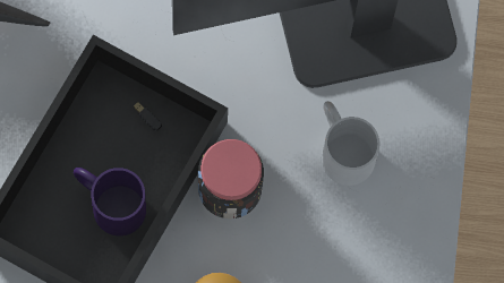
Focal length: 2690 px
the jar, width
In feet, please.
0.3 ft
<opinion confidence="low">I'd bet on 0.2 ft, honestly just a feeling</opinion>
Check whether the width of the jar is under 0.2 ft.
no
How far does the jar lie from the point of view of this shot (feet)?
11.1 ft
